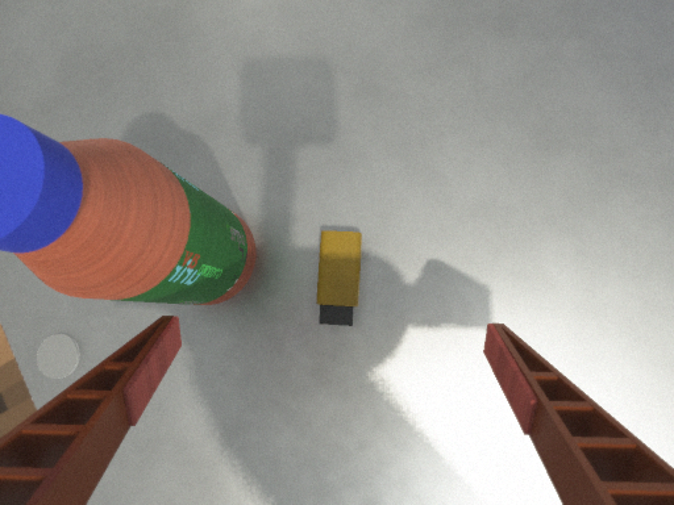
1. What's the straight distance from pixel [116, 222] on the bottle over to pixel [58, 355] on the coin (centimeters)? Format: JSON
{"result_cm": 14.5}
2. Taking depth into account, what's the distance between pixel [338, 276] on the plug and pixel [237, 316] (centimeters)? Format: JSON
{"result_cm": 5.5}
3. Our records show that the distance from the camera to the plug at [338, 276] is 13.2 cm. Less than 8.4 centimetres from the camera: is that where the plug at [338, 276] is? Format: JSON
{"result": false}
